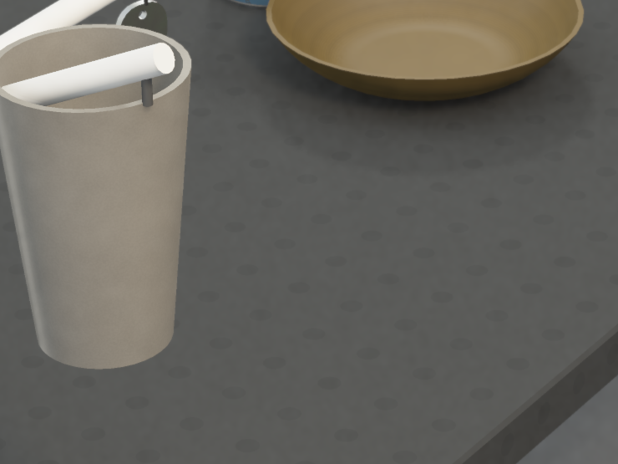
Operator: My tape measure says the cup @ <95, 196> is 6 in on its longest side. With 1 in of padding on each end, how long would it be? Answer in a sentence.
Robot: Going by the figure you gave, it's 8 in.
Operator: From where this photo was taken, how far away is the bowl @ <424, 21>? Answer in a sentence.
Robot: The depth is 76 in.
